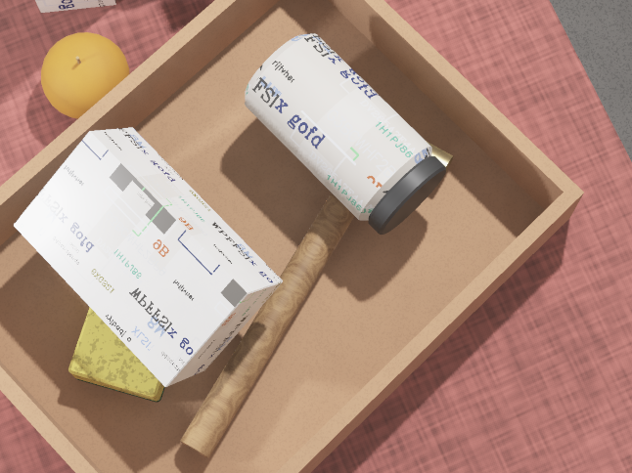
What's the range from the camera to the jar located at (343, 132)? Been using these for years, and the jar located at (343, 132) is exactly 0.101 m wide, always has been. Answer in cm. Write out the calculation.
Actual size = 10.1 cm, as given
Edge pixels: (308, 167), (379, 96)
Size in pixels = √((379 - 308)² + (167 - 96)²) = 100 px
Focal length ≈ 1610 px
Distance = focal length × actual size / size in pixels = 1610 × 10.1 / 100 = 162.6 cm
